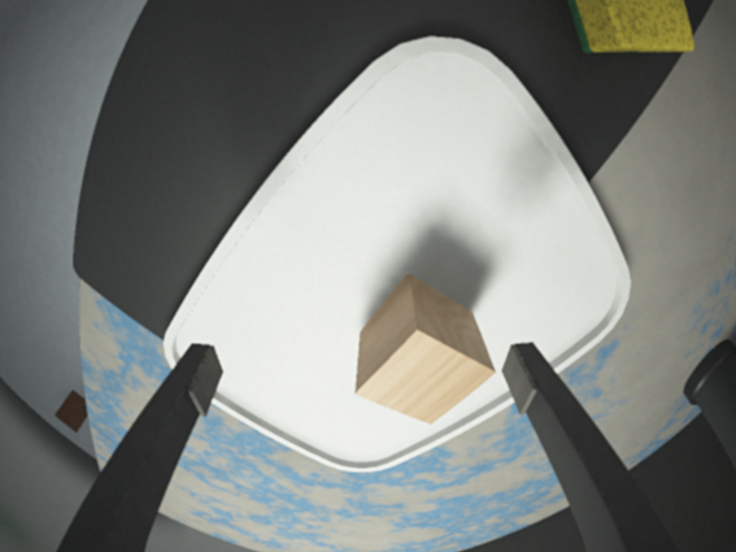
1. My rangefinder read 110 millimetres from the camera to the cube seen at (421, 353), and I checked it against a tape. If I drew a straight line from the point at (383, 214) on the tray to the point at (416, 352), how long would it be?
roughly 55 millimetres
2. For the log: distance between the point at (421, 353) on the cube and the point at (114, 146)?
roughly 169 millimetres
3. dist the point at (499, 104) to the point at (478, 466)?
roughly 269 millimetres
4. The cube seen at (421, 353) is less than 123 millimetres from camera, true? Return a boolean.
true
